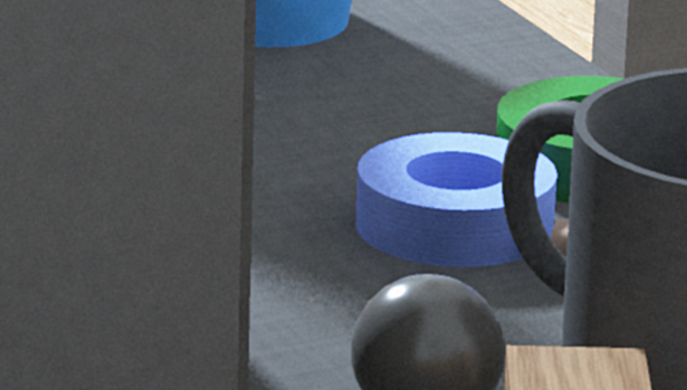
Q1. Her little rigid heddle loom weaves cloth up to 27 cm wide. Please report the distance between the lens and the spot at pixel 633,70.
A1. ~314.4 cm

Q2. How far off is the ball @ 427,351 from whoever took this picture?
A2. ~102.7 cm

